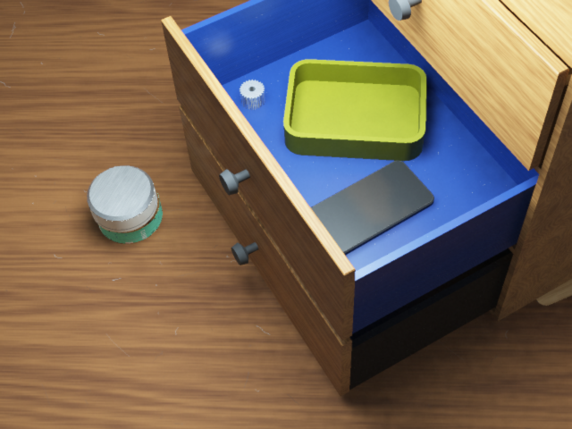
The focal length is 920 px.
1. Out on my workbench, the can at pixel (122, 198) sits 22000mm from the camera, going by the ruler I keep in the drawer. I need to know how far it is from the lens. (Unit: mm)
I think there's been a mix-up: it looks like 1144mm, not 22000mm.
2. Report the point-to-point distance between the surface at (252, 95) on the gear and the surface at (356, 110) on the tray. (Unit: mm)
125mm
